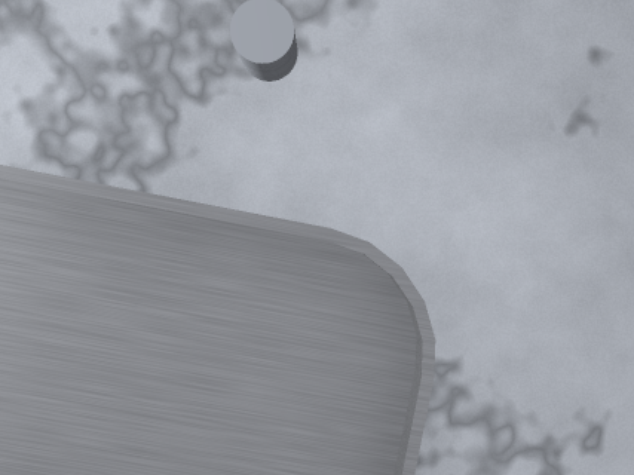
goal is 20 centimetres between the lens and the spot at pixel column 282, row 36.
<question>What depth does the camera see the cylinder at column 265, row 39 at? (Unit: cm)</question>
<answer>Approximately 25.1 centimetres</answer>
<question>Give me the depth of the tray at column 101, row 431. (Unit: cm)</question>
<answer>Approximately 27.8 centimetres</answer>
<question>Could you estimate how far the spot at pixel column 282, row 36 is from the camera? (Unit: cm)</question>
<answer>Approximately 25.1 centimetres</answer>
